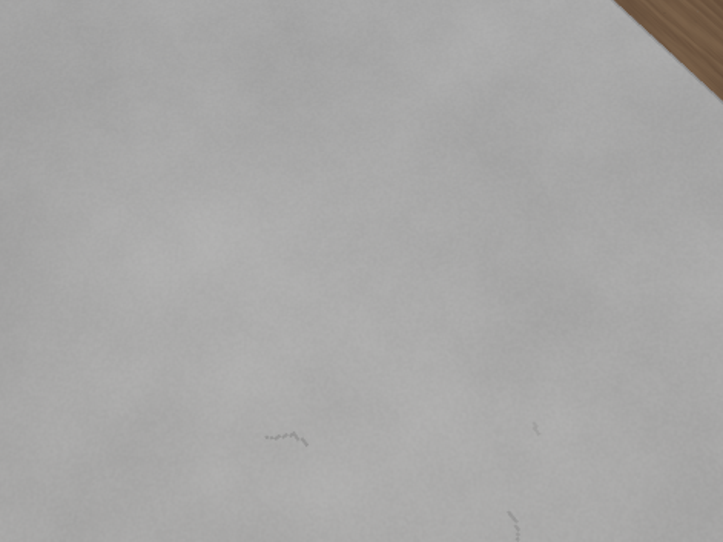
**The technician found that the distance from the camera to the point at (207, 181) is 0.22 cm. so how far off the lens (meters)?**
About 0.22 m, going by the photo. Is 0.22 cm a typo?

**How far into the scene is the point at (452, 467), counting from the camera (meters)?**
roughly 0.198 m

